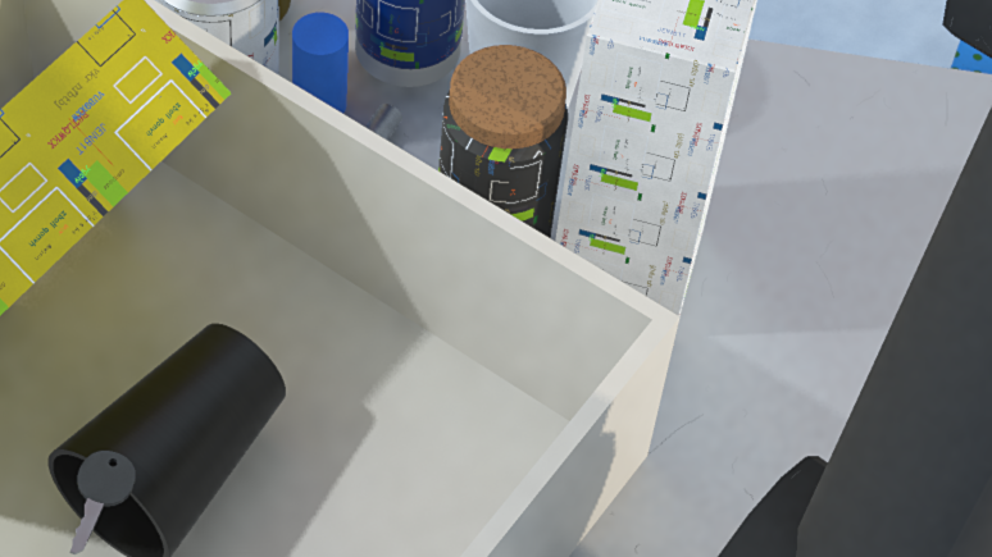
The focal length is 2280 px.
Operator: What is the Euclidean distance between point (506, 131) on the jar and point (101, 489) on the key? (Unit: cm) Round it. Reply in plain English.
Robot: I'd say 25 centimeters.
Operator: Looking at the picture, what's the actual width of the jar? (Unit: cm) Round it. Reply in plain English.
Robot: I'd put it at 6 centimeters.
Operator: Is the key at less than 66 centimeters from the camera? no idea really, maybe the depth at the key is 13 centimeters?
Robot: no
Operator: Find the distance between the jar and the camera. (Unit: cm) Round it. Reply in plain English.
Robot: Approximately 106 centimeters.
